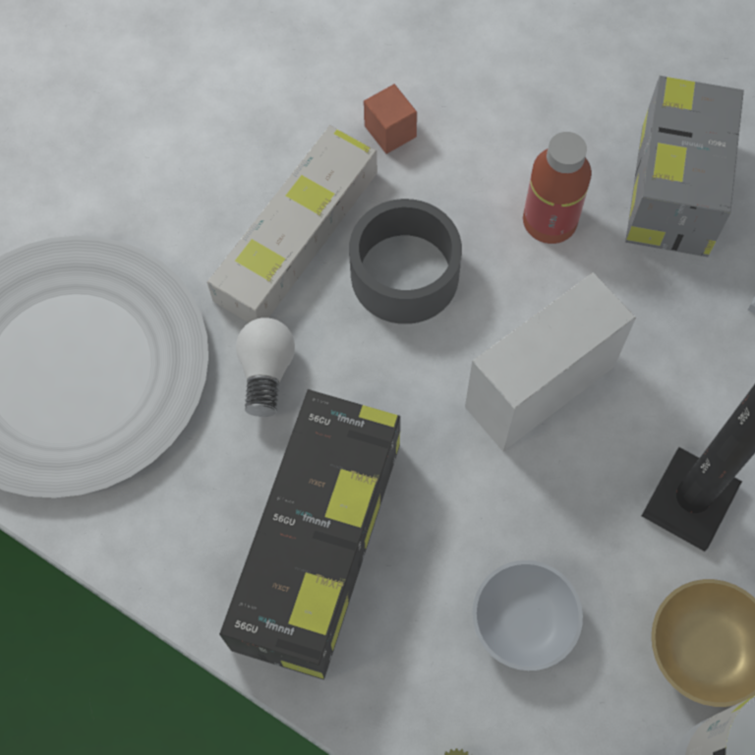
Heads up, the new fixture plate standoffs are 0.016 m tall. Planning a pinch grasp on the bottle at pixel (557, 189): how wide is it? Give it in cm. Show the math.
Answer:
Distance from the camera ≈ 97.5 cm
Edge pixels: (530, 179), (586, 195)
Apparent size = √((586 − 530)² + (195 − 179)²) = 58 px
Focal length ≈ 1210 px
Physical size = distance from the camera × apparent size / focal length = 97.5 × 58 / 1210 = 4.7 cm
